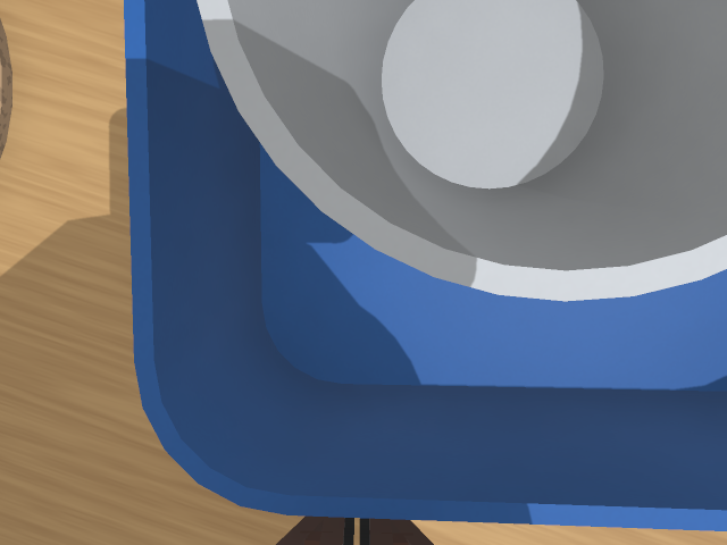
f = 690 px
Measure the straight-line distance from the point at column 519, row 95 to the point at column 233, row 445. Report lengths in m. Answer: 0.091
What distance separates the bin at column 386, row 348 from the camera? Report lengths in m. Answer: 0.155
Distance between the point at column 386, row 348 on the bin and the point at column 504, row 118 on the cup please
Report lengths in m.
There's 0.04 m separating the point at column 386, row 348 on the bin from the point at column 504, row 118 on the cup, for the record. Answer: 0.04
